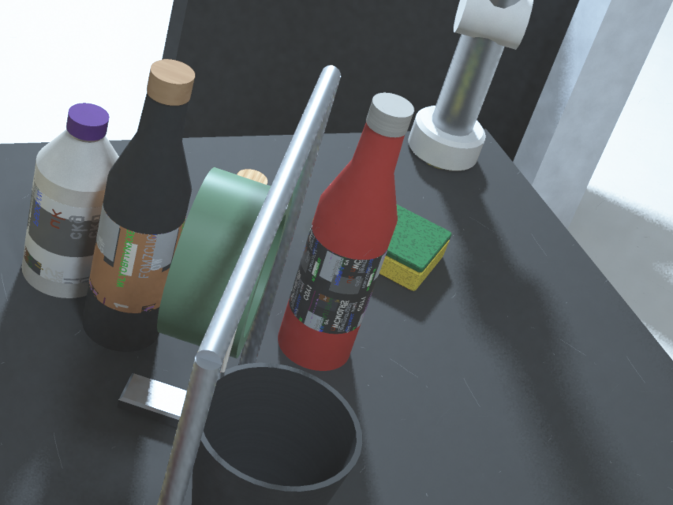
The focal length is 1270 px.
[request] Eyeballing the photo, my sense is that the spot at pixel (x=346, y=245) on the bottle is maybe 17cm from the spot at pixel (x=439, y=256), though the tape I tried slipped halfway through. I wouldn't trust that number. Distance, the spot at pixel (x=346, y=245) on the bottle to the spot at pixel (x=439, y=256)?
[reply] 23.4cm
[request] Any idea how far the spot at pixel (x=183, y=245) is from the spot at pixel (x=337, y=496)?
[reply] 28.6cm
